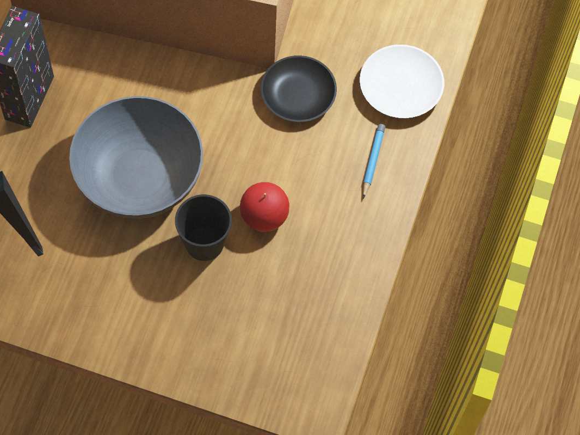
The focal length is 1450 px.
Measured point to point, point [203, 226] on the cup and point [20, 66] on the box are 0.33 metres apart.
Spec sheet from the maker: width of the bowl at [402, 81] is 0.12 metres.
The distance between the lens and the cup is 1.98 metres.
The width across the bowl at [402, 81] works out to 0.12 metres.
